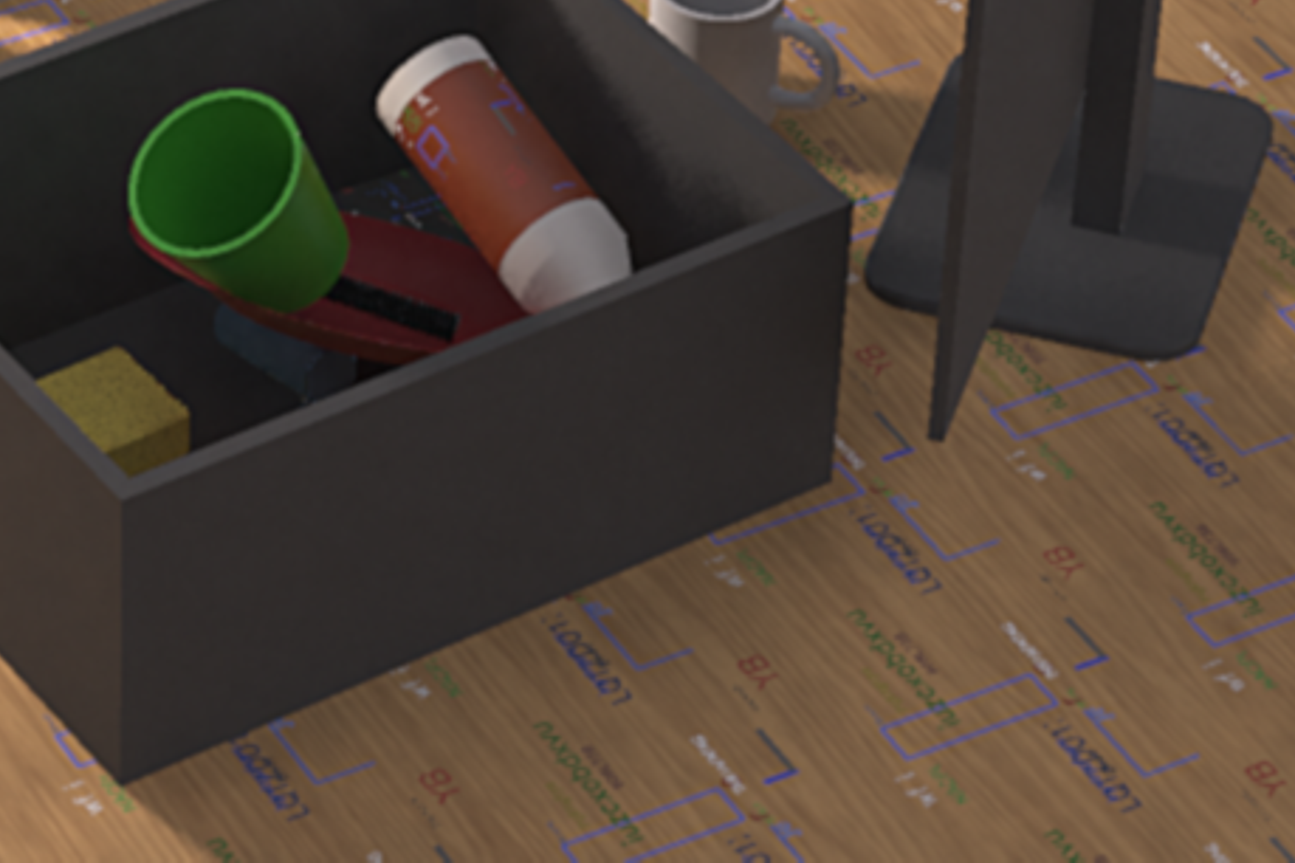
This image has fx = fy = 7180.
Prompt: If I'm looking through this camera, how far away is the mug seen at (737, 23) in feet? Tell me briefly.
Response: Its depth is about 11.8 feet.

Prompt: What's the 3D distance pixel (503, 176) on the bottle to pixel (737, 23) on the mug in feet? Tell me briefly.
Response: The distance is about 0.9 feet.

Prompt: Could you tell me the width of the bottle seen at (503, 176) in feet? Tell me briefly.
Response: It's about 0.2 feet across.

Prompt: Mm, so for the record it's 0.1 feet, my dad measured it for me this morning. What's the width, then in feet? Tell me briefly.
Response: You said it's 0.1 feet.

